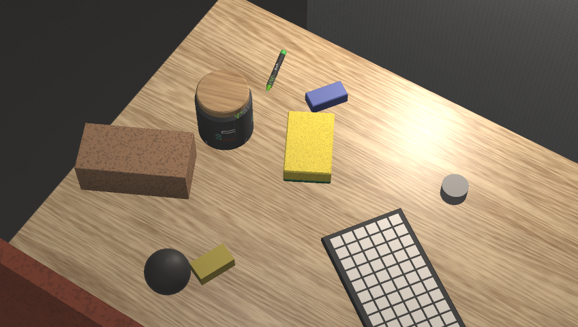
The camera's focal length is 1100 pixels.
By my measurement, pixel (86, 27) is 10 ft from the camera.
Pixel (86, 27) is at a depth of 10 ft.
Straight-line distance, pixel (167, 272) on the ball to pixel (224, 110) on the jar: 1 ft.
